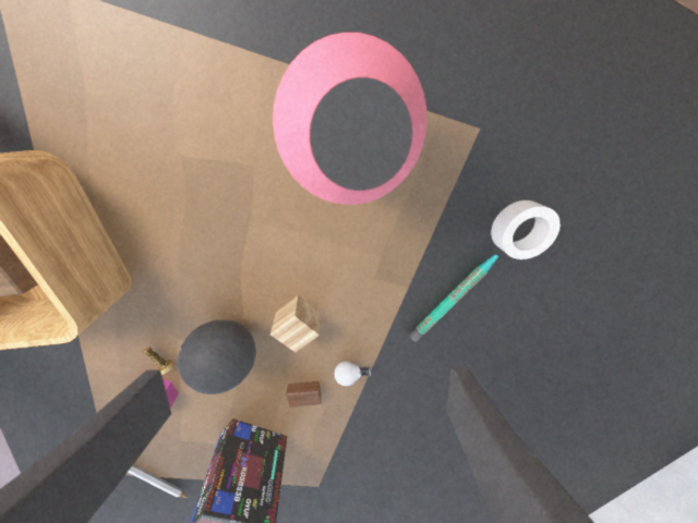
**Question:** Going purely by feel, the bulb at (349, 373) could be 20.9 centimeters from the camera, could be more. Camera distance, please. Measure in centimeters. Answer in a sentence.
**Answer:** It's 30.4 centimeters away.

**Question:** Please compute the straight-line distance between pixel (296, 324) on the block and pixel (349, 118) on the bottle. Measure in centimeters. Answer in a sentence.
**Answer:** The distance is about 20.6 centimeters.

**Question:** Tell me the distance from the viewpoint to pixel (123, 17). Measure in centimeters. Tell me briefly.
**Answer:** About 16.9 centimeters from the camera.

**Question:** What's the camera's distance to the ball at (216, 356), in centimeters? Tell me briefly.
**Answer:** Around 23.2 centimeters.

